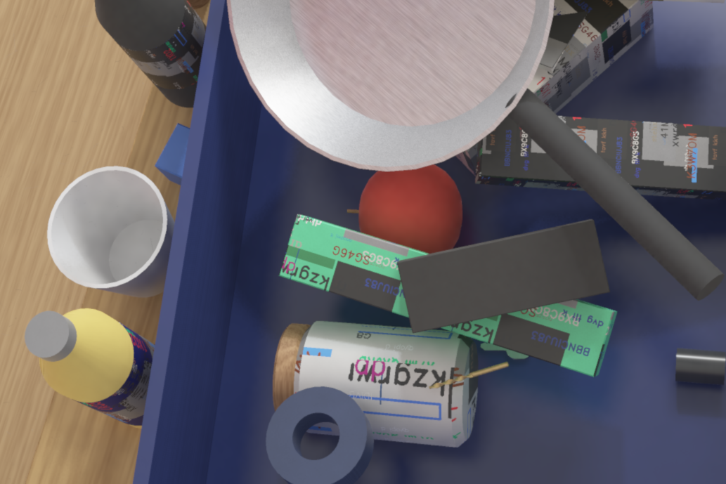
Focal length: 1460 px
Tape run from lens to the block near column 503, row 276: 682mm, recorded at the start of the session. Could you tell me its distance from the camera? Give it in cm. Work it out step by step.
Distance from the camera ≈ 68.2 cm (from the question)
Answer: 68.2 cm
